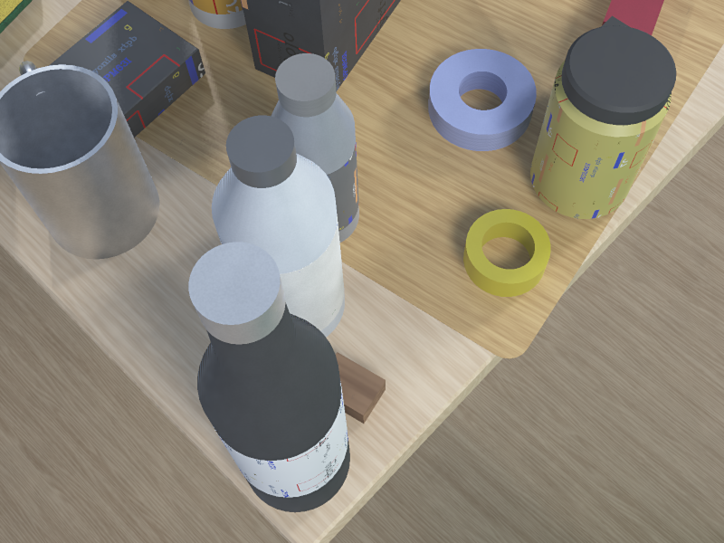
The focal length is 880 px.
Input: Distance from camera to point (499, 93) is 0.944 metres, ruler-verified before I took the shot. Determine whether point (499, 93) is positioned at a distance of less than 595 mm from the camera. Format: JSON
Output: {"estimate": false}
